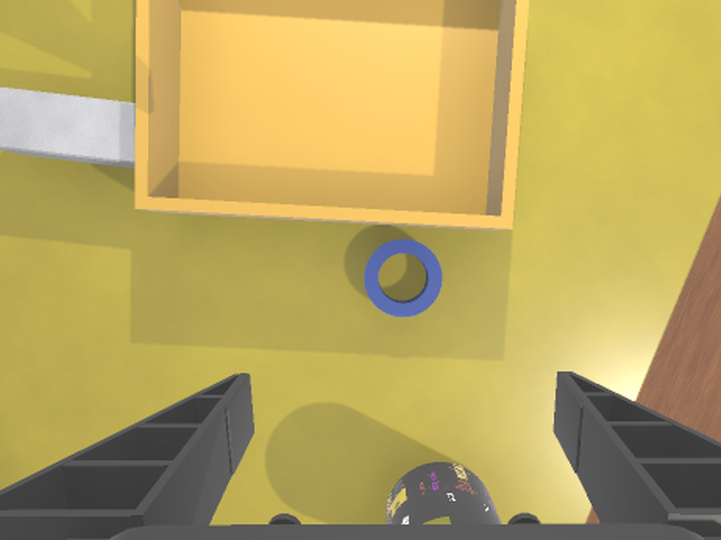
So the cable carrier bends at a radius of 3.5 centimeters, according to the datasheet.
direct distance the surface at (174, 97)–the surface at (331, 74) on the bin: 9.9 centimeters
